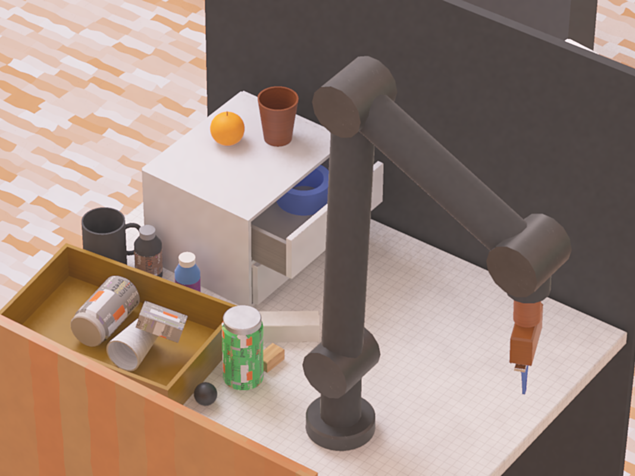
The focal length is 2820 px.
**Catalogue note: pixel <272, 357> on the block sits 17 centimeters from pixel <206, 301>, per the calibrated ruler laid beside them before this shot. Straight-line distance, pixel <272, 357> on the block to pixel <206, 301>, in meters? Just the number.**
0.17

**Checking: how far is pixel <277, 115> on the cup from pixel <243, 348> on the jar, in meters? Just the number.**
0.49

